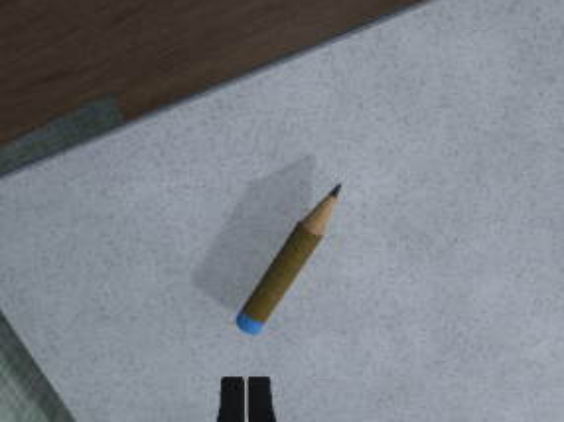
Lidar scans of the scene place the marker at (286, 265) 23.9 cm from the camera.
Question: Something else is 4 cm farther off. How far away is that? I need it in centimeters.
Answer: 27.9

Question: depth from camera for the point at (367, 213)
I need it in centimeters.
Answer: 24.8

